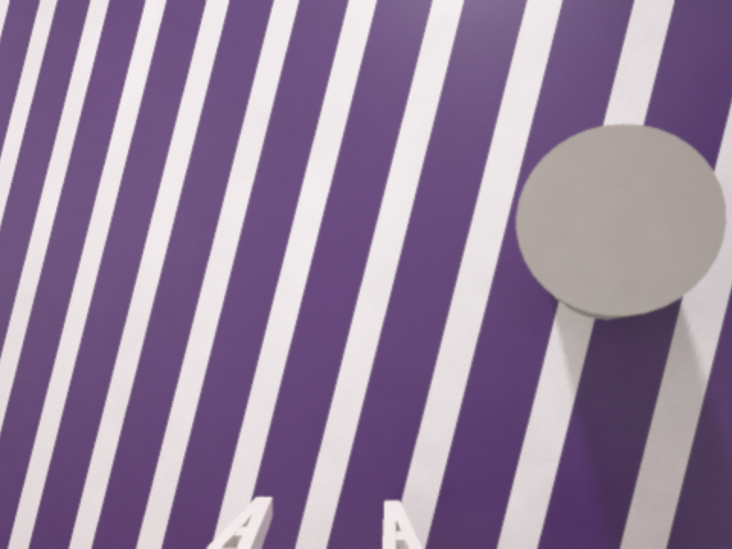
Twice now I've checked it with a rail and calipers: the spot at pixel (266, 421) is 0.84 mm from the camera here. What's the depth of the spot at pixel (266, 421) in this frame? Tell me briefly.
It looks closer to 152 mm, so I'd double-check that 0.84 mm.
